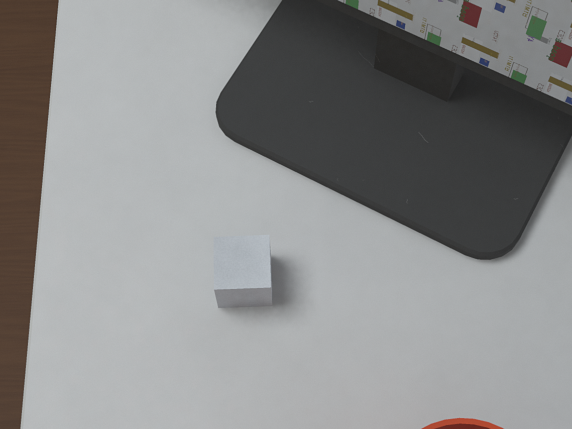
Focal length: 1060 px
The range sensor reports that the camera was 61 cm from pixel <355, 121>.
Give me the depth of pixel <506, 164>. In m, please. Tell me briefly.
The camera is separated from pixel <506, 164> by 0.597 m.
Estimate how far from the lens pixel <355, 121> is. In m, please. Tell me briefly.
Pixel <355, 121> is at a depth of 0.61 m.
